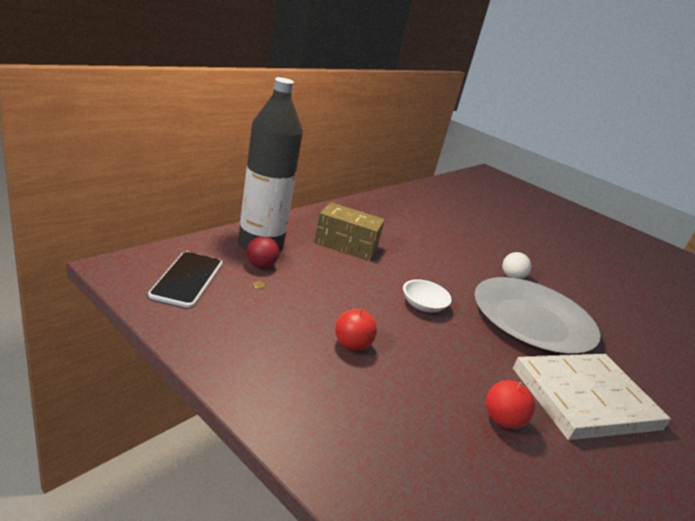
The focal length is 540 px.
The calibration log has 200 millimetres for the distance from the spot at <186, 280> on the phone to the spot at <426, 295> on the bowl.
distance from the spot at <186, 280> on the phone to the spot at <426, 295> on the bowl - 200 millimetres.
